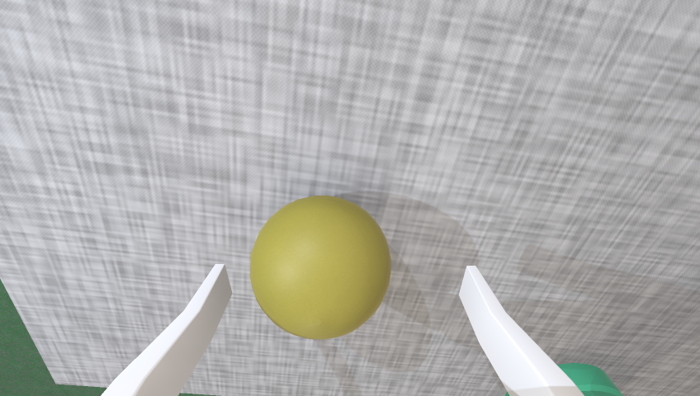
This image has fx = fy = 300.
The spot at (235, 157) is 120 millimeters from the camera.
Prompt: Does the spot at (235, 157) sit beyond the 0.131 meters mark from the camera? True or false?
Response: false

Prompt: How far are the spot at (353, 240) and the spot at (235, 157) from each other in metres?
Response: 0.062 meters

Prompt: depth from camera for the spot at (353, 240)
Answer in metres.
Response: 0.093 meters

